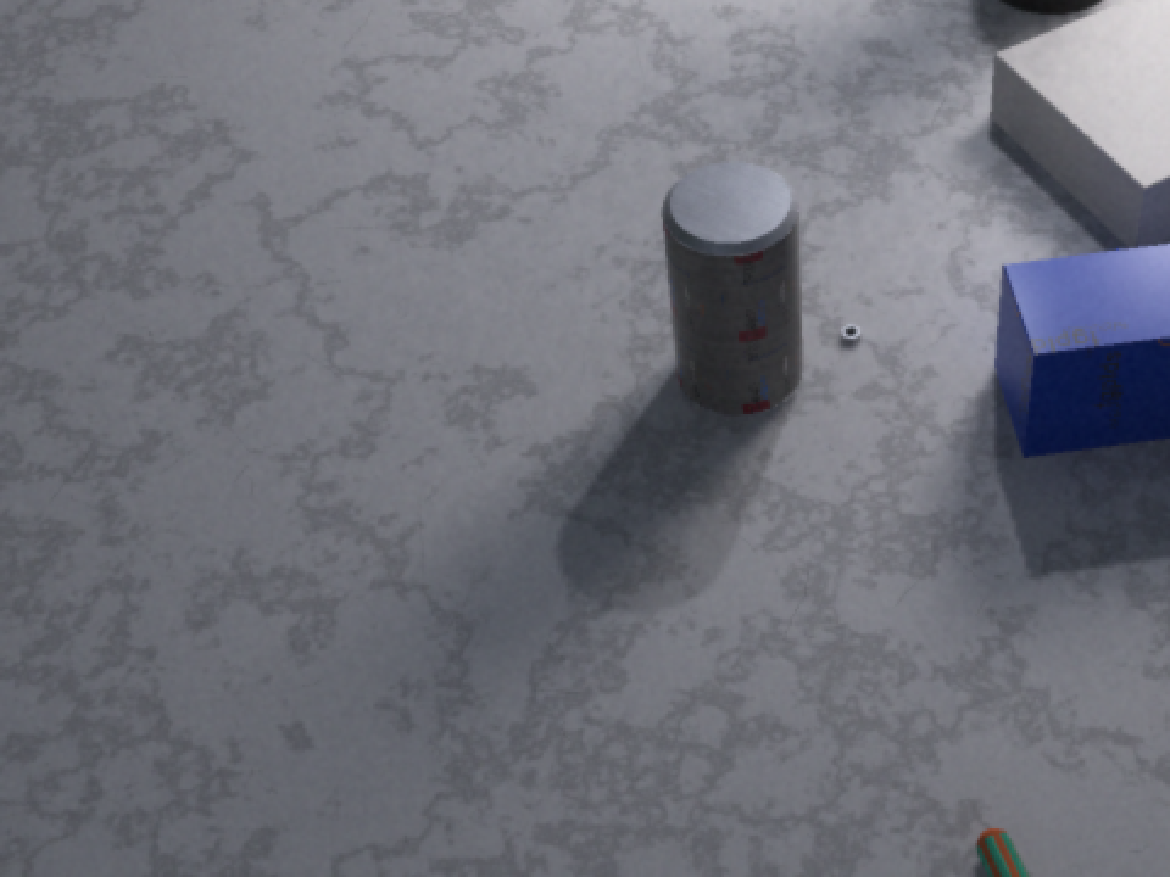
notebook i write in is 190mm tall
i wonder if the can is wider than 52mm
yep
